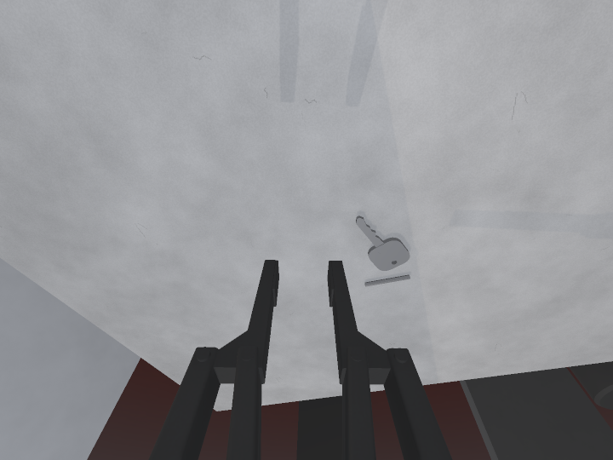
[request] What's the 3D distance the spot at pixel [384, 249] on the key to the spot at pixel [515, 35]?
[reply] 0.129 metres.
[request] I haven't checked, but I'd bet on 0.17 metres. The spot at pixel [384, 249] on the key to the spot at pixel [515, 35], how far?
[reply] 0.129 metres.
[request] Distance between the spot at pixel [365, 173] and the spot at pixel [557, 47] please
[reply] 0.1 metres.
